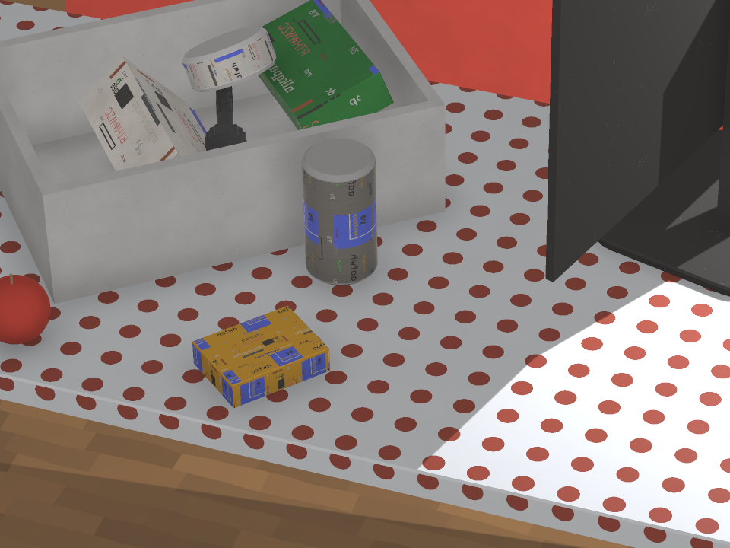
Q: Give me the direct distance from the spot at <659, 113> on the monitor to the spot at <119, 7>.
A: 1.05 m
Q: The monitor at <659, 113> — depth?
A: 2.42 m
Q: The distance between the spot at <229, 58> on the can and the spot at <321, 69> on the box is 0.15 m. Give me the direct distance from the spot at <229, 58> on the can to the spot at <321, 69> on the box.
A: 0.15 m
